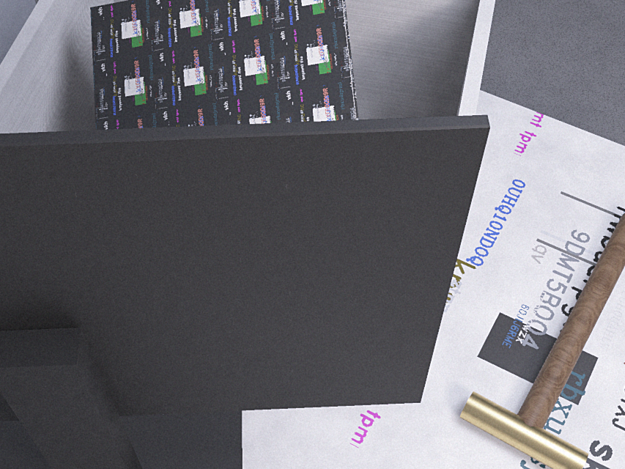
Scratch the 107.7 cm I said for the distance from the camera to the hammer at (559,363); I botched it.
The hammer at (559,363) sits 81.8 cm from the camera.
